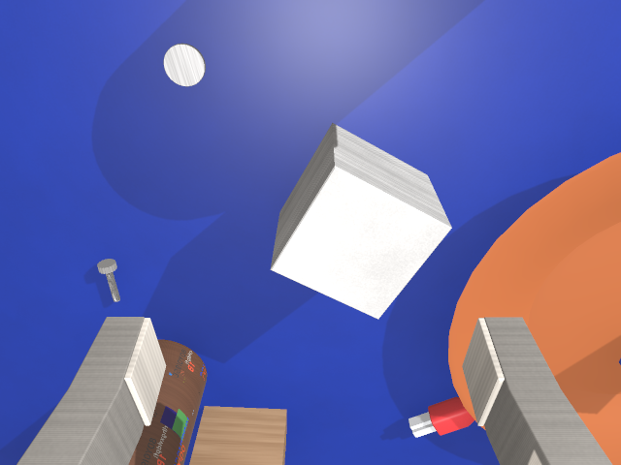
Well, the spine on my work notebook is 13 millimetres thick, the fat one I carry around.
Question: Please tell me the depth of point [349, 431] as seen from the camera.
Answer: around 341 millimetres

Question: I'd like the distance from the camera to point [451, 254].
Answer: around 268 millimetres

